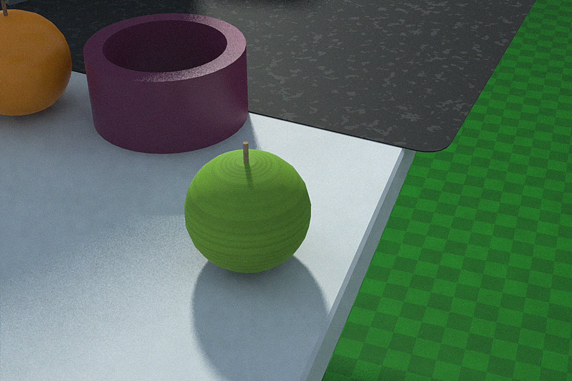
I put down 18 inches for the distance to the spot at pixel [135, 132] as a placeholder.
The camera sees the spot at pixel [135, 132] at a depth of 19.4 inches.
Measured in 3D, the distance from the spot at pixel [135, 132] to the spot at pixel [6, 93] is 3.3 inches.
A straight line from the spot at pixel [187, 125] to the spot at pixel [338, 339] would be 42.7 inches long.
